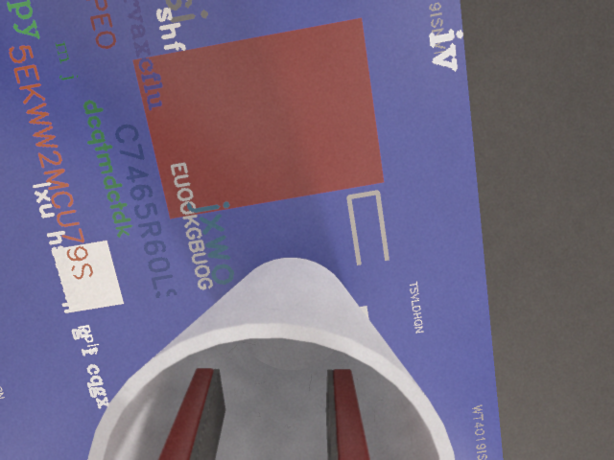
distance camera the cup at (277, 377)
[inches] 6.9
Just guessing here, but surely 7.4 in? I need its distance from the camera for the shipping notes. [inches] 6.9
